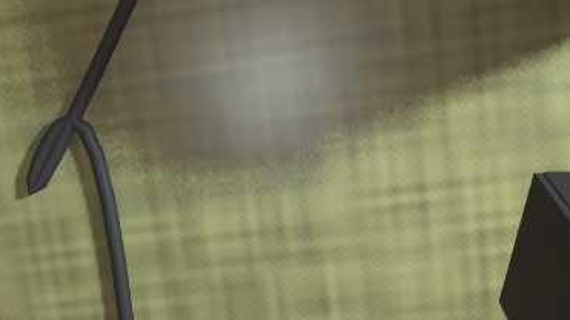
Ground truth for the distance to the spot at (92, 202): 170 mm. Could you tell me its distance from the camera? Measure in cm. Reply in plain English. It's 17 centimeters, as stated.
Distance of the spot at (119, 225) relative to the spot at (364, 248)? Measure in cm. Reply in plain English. I get 6.6 centimeters.
